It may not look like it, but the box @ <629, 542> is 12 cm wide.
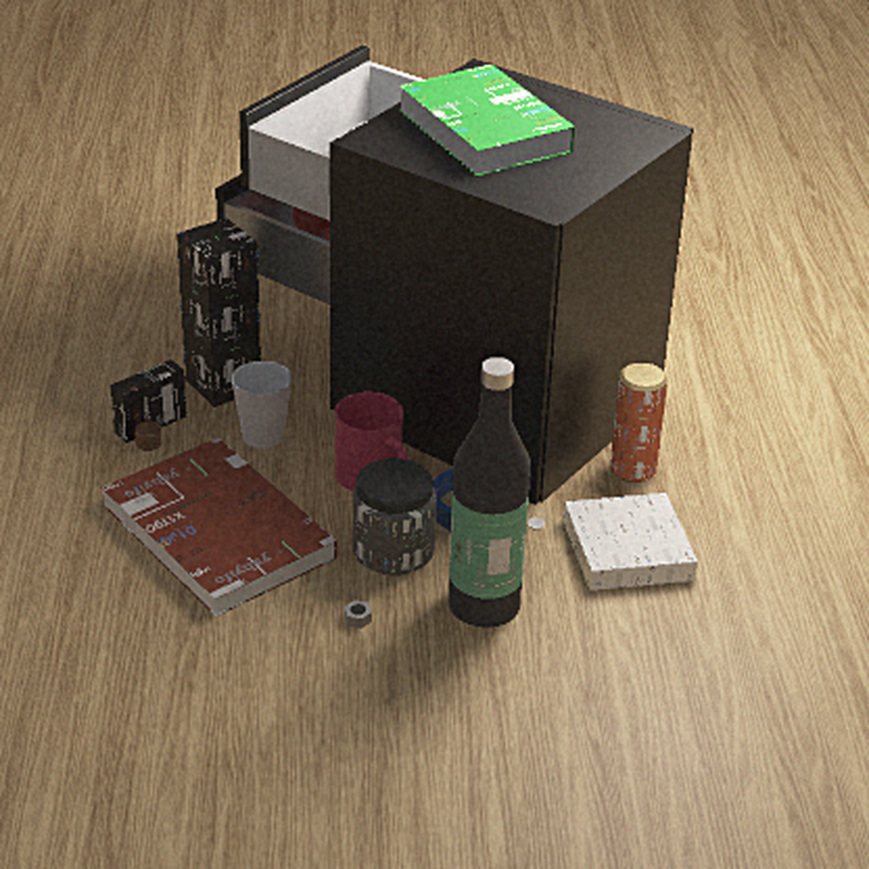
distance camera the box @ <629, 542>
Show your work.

Real span ≈ 12.0 cm (from the question)
Edge pixels: (573, 546), (684, 536)
Apparent span = √((684 - 573)² + (546 - 536)²) = 111 px
Focal length ≈ 1830 px
Depth = focal length × real span / apparent span = 1830 × 12.0 / 111 = 197.8 cm
